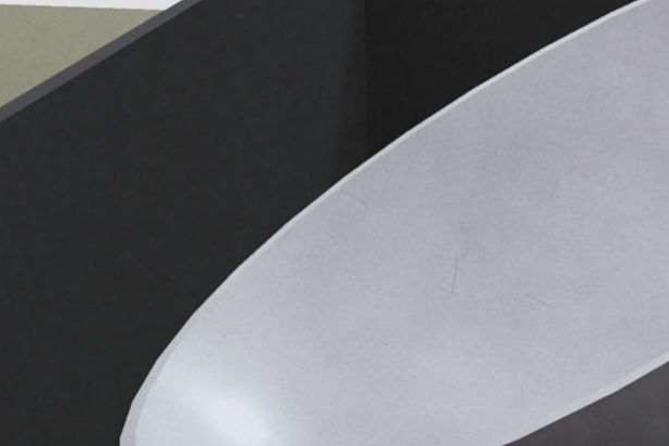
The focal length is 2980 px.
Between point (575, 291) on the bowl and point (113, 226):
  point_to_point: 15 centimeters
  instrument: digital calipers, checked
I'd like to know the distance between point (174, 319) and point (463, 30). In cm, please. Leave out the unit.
21.9
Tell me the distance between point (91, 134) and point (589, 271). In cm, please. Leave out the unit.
14.2
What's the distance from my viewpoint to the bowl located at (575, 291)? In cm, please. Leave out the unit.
53.7
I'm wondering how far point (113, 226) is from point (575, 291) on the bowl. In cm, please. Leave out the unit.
15
